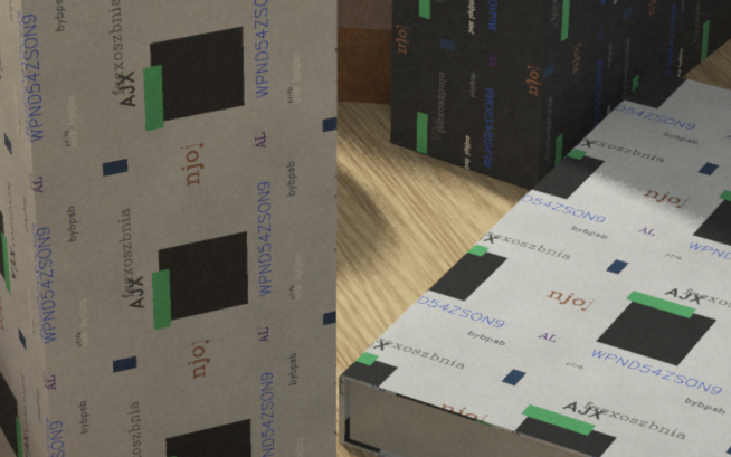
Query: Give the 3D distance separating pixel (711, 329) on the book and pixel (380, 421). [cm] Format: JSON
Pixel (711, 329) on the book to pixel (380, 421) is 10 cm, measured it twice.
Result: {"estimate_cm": 10}
